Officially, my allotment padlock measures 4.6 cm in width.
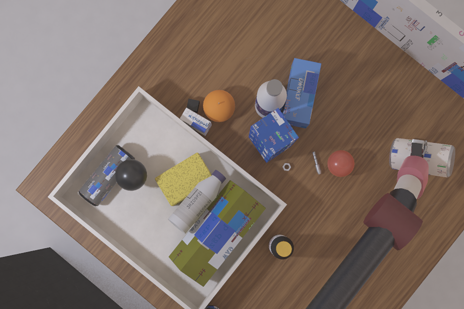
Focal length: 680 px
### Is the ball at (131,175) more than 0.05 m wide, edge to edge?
yes

